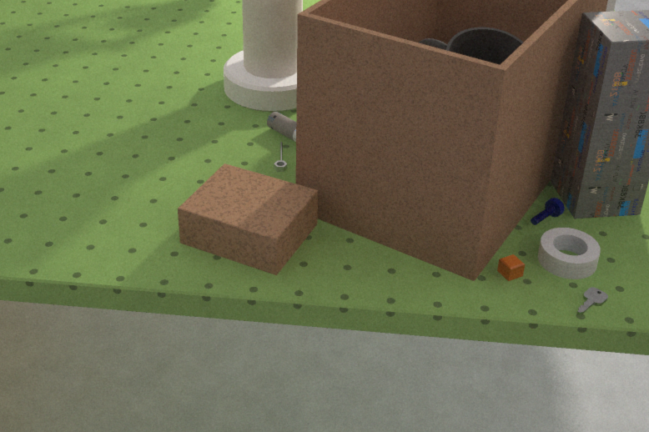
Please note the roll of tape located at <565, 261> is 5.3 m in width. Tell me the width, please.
It looks closer to 5.3 cm, so I'd double-check that 5.3 m.

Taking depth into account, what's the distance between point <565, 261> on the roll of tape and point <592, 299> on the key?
Approximately 4.2 cm

